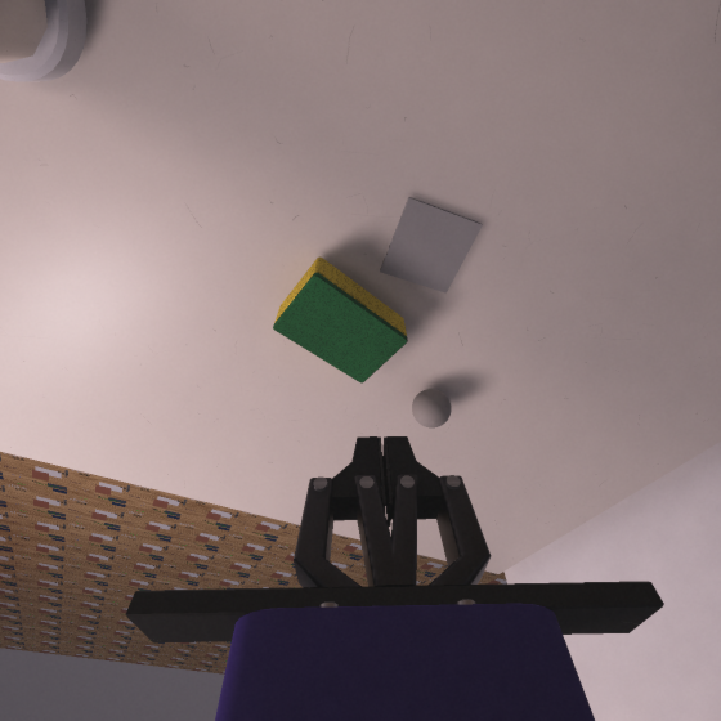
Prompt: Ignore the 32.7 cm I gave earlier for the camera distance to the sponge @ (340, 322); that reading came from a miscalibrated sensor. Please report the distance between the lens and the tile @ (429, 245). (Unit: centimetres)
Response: 29.3 cm

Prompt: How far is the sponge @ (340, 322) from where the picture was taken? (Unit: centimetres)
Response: 29.7 cm

